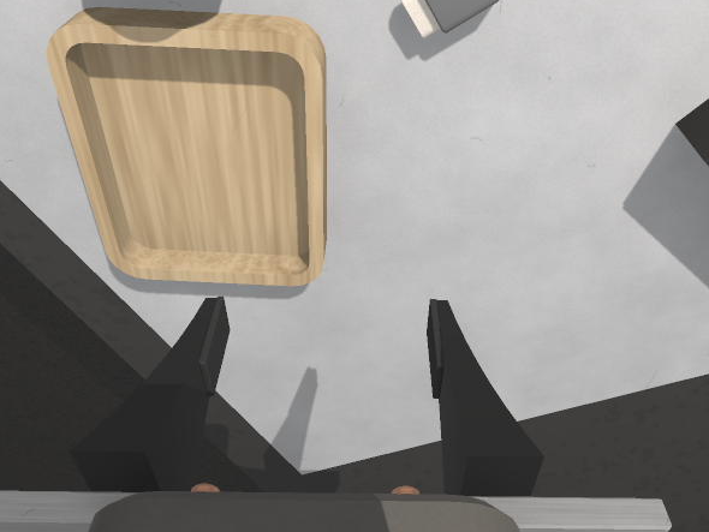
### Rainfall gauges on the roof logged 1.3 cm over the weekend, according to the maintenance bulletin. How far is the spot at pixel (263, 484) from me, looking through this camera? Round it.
Somewhere near 39 cm.

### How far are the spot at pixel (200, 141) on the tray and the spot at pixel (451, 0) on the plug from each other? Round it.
That's roughly 10 cm.

